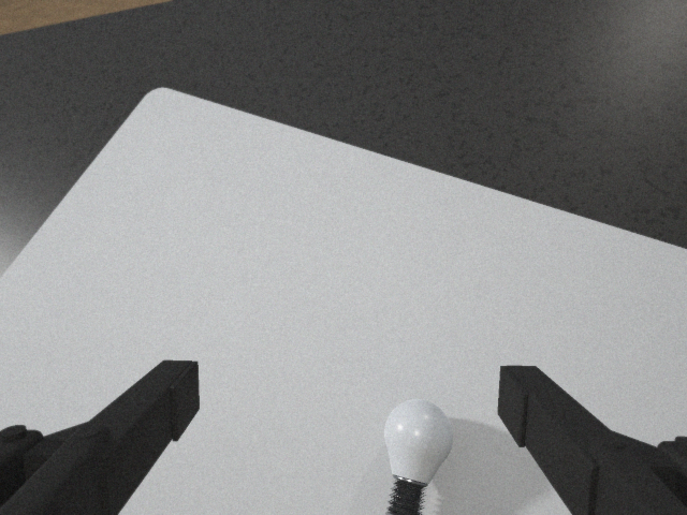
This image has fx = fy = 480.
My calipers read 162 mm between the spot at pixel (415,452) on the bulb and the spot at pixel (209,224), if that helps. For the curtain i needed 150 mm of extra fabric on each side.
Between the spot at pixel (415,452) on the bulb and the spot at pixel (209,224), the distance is 162 mm.
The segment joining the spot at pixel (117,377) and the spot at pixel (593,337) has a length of 219 mm.
